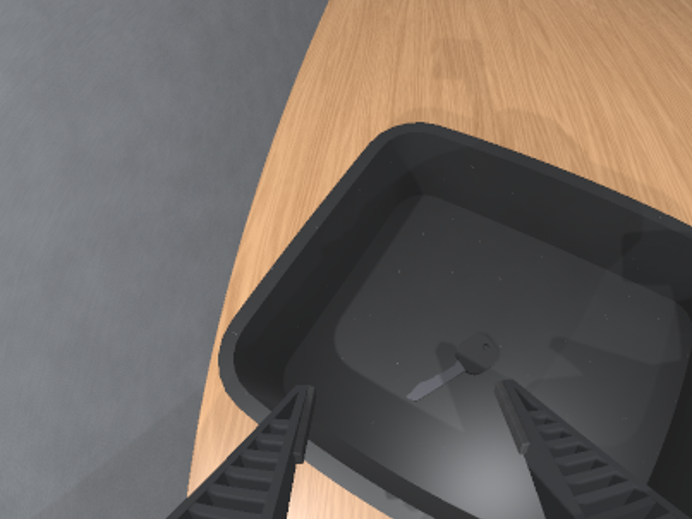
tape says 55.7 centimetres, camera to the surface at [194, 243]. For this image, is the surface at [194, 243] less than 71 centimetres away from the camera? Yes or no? Yes.
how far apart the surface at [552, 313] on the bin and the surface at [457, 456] Approx. 9.1 centimetres.
